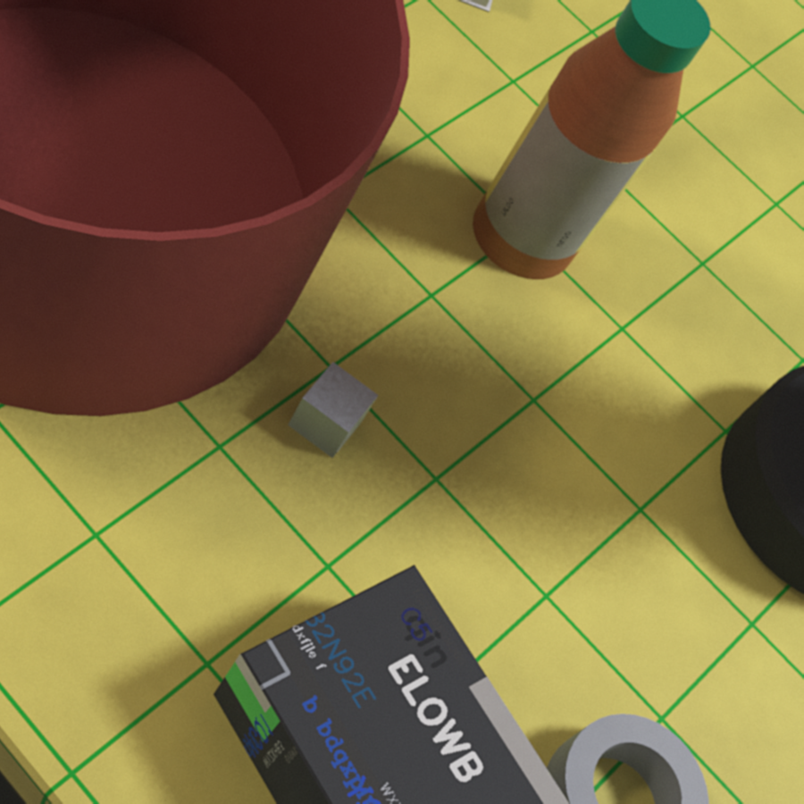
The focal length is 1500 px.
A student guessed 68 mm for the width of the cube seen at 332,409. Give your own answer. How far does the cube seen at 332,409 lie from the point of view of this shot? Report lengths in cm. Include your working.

Physical size ≈ 2.2 cm
Edge pixels: (308, 391), (356, 427)
Size in pixels = √((356 - 308)² + (427 - 391)²) = 60 px
Depth = focal length · physical size / size in pixels = 1500 · 2.2 / 60 = 55.0 cm
